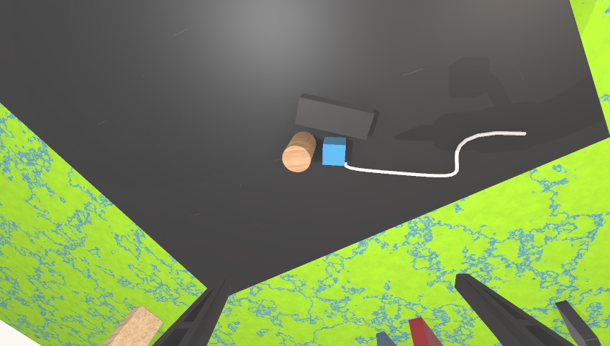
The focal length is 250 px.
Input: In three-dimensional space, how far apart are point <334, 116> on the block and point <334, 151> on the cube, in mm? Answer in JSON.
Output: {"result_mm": 51}
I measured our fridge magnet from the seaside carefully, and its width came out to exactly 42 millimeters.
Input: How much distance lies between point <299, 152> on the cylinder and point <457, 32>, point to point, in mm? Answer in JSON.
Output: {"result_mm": 248}
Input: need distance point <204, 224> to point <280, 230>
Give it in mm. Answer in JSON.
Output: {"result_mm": 166}
